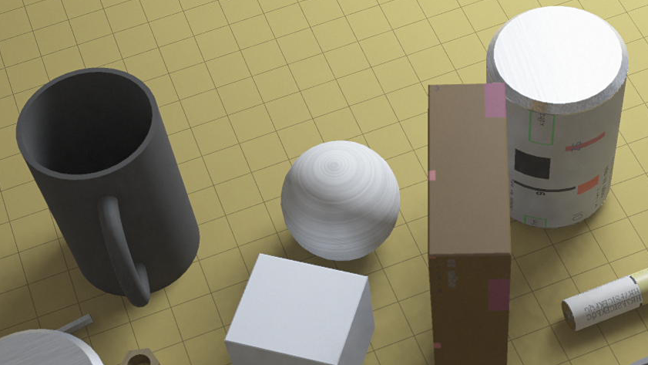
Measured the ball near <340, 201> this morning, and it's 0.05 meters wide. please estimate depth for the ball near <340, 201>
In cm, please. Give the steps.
True size = 5.0 cm, as given
Edges: (280, 200), (399, 200)
Apparent size = 399 - 280 = 119 px
Focal length ≈ 1270 px
Depth = focal length * true size / apparent size = 1270 * 5.0 / 119 = 53.4 cm
